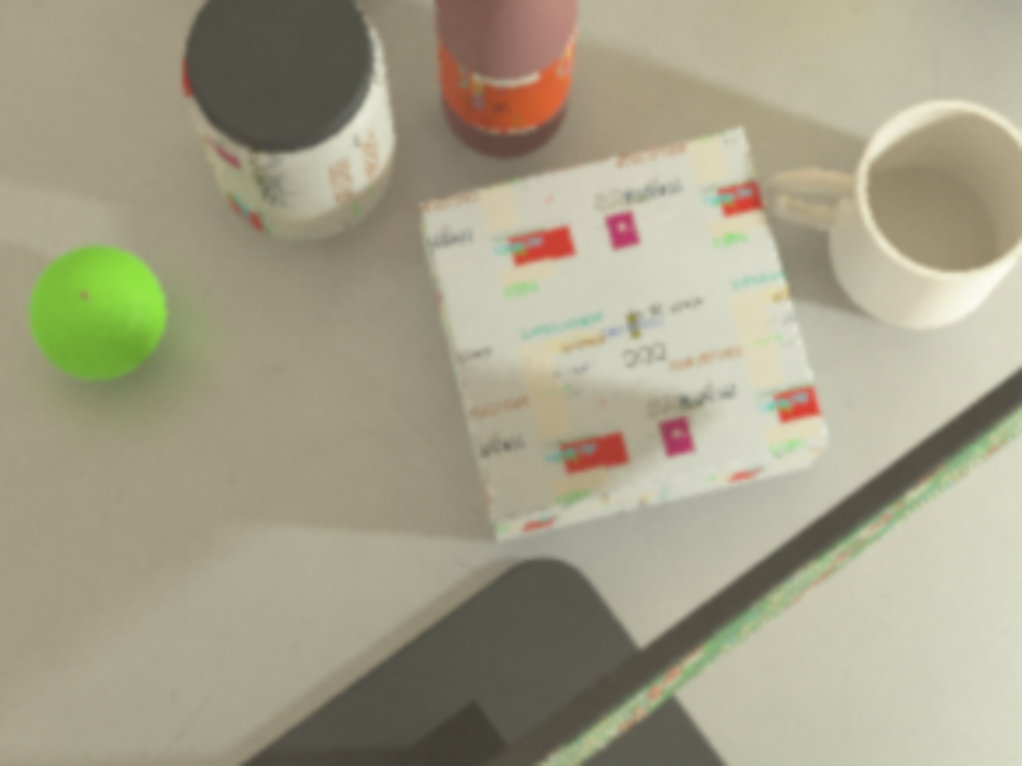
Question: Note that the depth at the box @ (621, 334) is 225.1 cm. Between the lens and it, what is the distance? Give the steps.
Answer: Distance ~ 225.1 cm (as stated)
So the depth is 225.1 cm.
